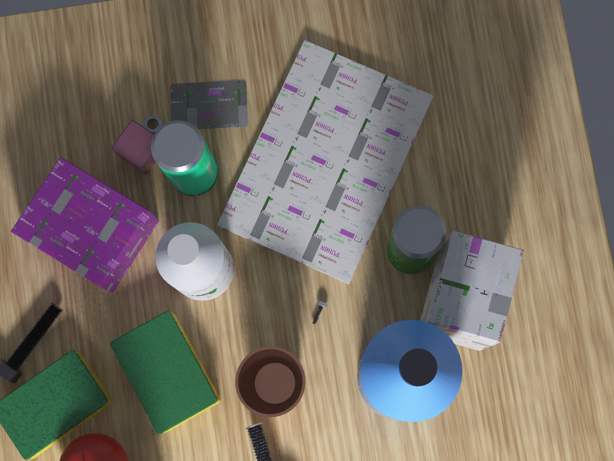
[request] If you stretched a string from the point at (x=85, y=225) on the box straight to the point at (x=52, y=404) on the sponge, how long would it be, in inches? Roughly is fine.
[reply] 8 inches
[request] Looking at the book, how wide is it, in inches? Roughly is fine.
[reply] 6 inches
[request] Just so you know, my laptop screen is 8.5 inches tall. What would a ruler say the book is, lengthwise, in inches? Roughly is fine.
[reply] 9 inches
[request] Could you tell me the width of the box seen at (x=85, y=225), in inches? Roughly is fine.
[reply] 5 inches
